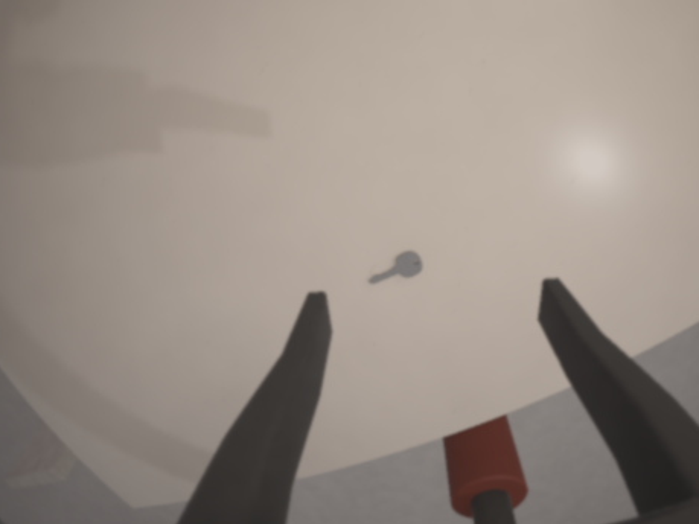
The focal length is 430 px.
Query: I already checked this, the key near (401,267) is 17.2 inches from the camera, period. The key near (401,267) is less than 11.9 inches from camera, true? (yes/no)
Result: no
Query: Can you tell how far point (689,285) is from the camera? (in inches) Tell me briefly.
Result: The depth is 16.4 inches.
